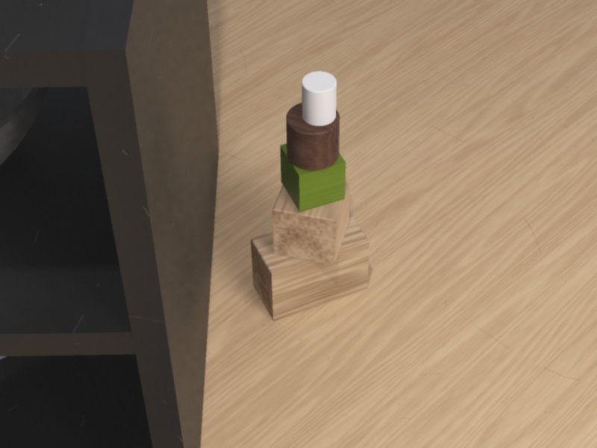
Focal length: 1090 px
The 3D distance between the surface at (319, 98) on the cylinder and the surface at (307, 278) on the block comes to 13 cm.
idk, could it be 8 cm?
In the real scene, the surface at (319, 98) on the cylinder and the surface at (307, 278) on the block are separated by 13 cm, point to point.
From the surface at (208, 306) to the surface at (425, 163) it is 20 cm.
